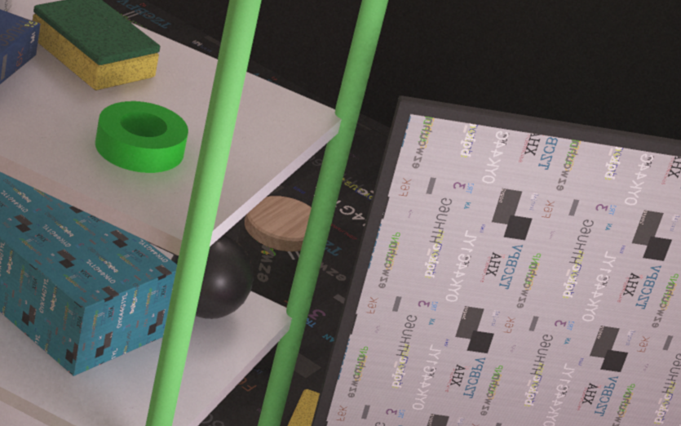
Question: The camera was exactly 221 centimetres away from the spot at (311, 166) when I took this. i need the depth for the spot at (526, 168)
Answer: 135.5 centimetres.

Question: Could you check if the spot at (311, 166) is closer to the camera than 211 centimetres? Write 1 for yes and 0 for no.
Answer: 0

